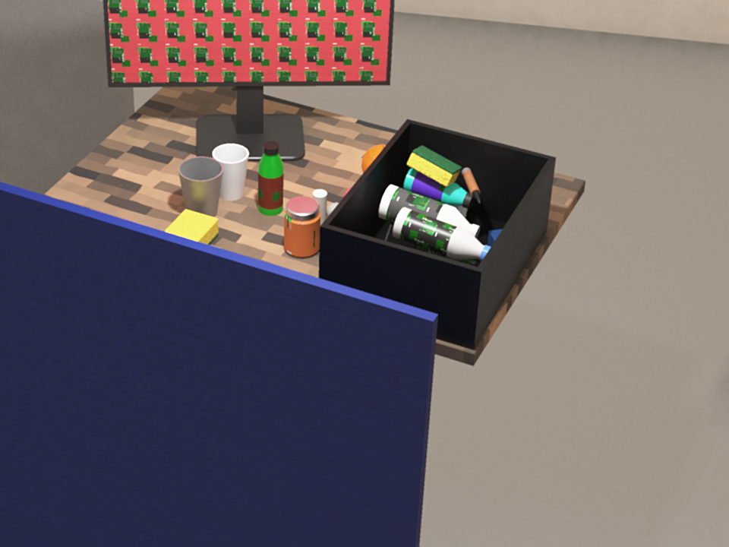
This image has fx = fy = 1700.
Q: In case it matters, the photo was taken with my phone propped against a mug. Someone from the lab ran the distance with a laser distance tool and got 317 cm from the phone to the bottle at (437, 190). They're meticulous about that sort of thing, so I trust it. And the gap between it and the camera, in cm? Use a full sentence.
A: The distance between the lens and the bottle at (437, 190) is 317 cm.
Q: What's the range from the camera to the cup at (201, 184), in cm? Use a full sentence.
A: The range from the camera to the cup at (201, 184) is 319 cm.
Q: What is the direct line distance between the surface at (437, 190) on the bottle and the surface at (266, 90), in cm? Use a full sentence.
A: As the crow flies, the surface at (437, 190) on the bottle to the surface at (266, 90) is 202 cm.
